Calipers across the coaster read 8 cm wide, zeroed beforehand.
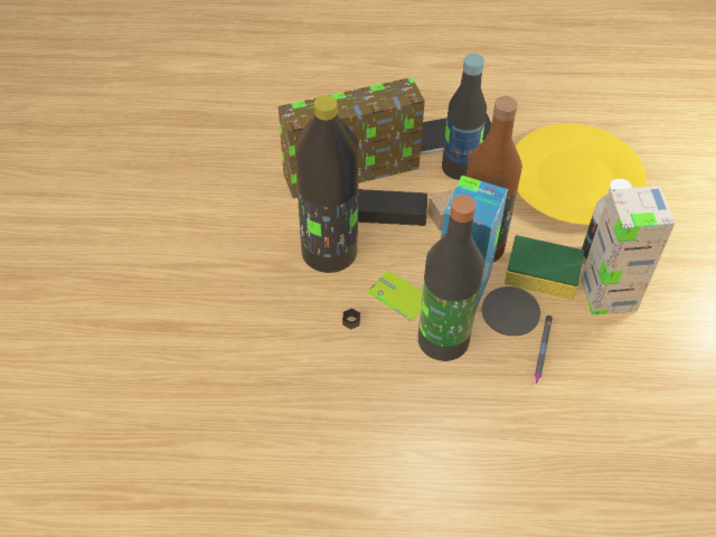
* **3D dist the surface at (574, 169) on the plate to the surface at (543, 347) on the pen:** 34 cm
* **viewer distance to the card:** 134 cm
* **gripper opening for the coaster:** 8 cm
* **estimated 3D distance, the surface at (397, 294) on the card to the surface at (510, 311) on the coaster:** 16 cm
